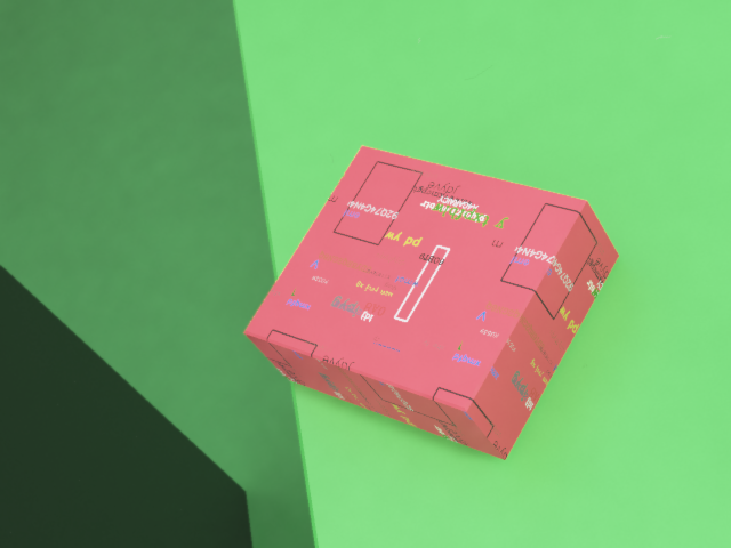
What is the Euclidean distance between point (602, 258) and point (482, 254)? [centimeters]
4.1 centimetres
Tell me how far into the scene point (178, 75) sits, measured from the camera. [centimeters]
187.4 centimetres
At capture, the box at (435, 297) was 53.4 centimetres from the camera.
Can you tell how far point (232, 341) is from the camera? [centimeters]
161.9 centimetres
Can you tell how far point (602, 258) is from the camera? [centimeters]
54.5 centimetres
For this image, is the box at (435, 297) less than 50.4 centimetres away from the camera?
No
